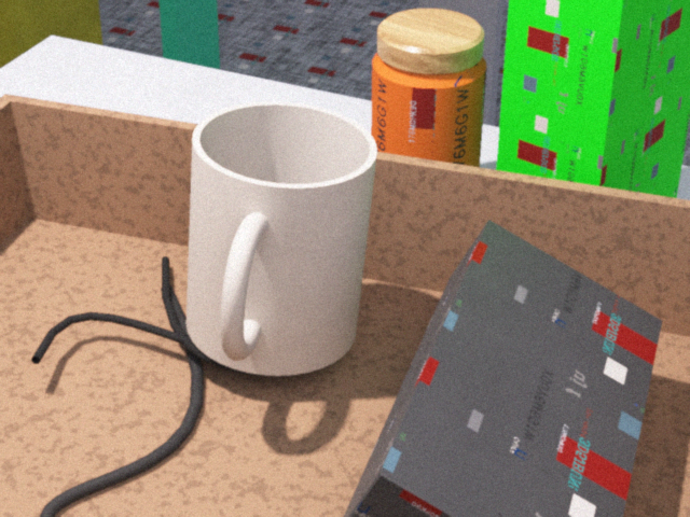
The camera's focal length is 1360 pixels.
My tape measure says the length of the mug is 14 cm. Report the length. 14 cm
